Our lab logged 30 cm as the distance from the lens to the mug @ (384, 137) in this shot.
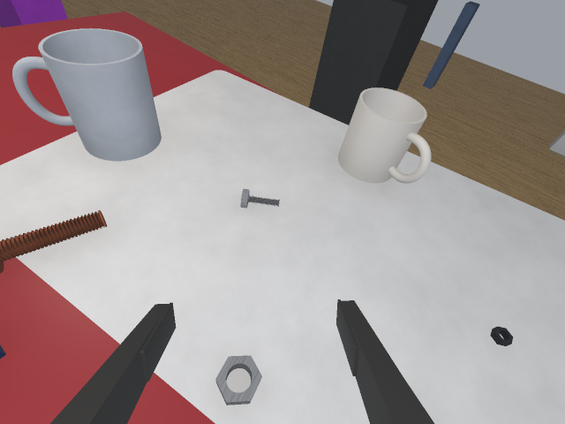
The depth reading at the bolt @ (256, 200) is 29 cm.
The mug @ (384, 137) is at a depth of 30 cm.
